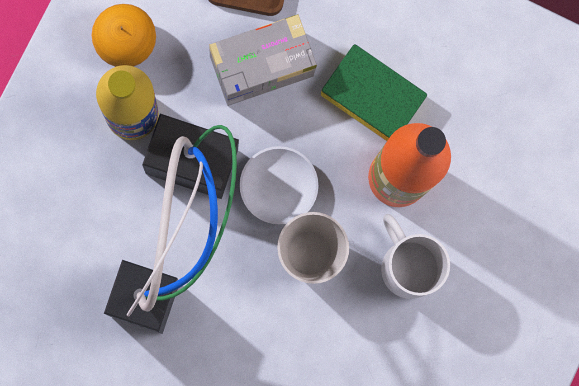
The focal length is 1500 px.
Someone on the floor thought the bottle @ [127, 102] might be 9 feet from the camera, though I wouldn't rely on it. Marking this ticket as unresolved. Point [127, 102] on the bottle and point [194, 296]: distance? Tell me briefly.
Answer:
I'd say 0.9 feet.
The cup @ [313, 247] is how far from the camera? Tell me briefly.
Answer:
Close to 6.1 feet.
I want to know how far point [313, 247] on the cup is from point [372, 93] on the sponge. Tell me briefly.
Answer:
About 0.7 feet apart.
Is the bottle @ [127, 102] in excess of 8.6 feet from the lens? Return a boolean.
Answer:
false
